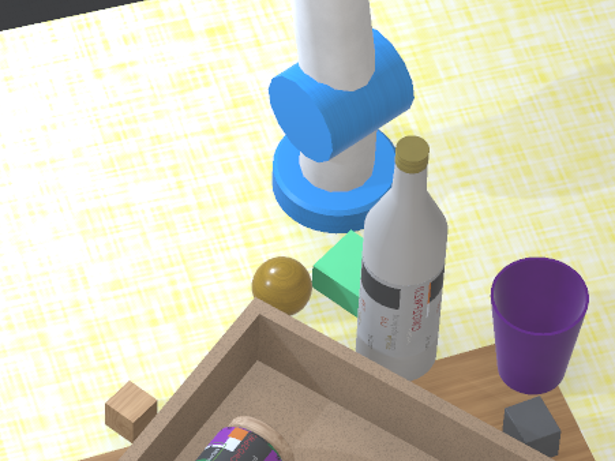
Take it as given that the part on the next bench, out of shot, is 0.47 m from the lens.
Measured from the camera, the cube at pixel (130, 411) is 4.58 m away.
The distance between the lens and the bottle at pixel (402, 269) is 4.51 m.
